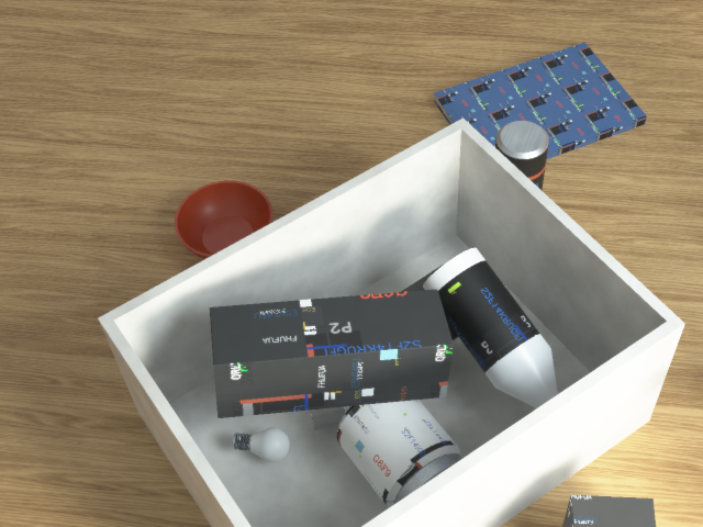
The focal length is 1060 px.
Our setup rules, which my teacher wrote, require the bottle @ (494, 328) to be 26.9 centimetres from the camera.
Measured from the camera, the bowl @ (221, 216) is 119.8 centimetres away.
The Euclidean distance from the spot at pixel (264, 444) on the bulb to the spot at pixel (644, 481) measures 35.5 centimetres.
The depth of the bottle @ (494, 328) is 95.8 centimetres.
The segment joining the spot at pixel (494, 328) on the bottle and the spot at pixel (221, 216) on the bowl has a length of 38.3 centimetres.
